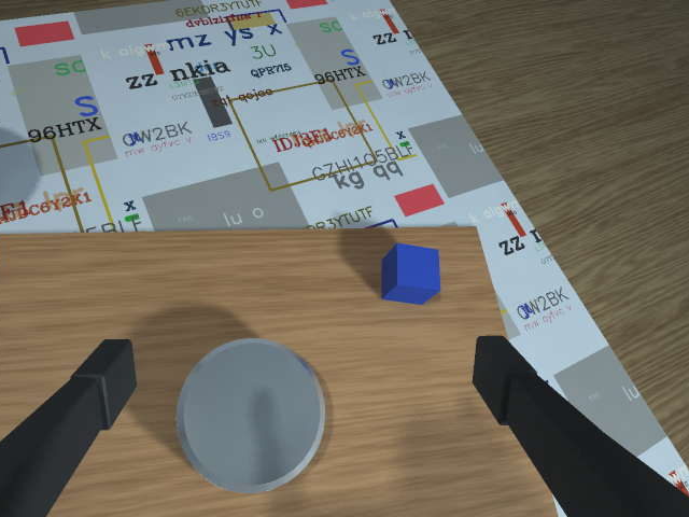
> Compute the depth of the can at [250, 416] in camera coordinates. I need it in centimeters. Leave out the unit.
26.7
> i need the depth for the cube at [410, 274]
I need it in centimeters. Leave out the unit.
33.7
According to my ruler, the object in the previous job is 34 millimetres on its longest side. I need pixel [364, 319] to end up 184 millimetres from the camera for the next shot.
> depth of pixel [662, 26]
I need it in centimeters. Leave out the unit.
211.2
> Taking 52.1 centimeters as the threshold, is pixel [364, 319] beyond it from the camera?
Nope.
